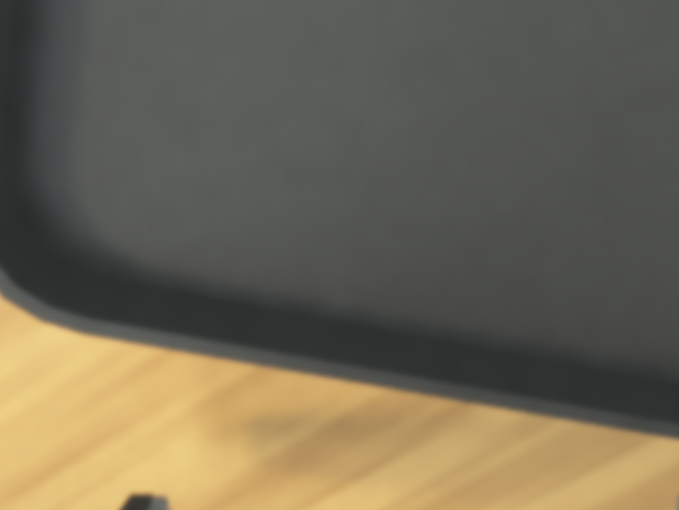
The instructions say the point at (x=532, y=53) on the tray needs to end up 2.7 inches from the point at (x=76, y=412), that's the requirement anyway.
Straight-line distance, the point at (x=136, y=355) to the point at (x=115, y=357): 0.1 inches.
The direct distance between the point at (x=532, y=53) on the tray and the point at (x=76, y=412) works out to 3.1 inches.
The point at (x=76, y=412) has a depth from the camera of 5.5 inches.
